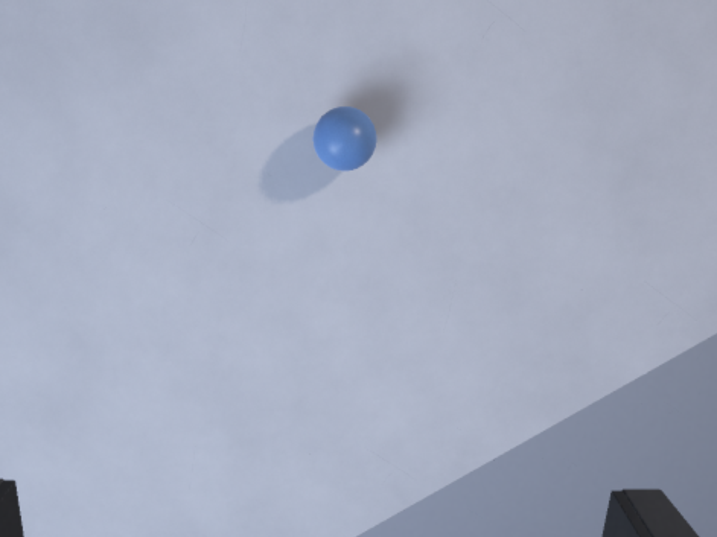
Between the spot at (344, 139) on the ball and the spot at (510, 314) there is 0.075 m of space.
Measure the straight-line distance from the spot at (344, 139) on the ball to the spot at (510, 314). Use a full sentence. The direct distance between the spot at (344, 139) on the ball and the spot at (510, 314) works out to 0.075 m.
